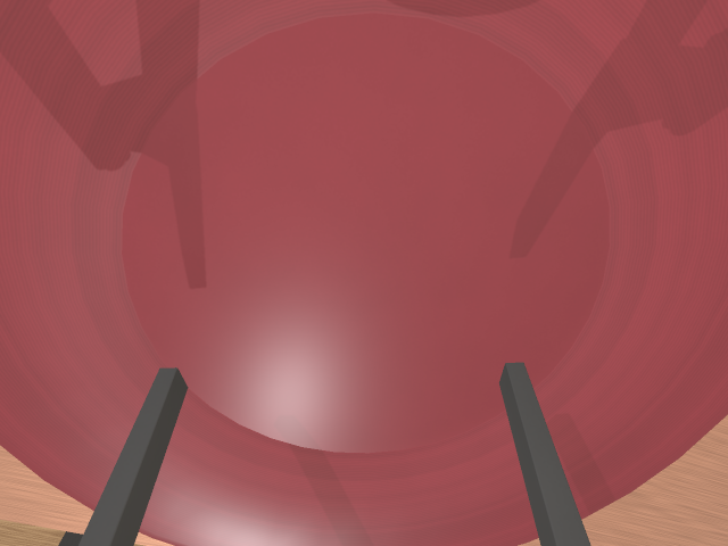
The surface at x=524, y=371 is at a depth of 12 cm.
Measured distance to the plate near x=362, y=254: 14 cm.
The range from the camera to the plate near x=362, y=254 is 14 cm.
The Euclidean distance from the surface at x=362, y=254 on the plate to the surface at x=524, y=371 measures 6 cm.
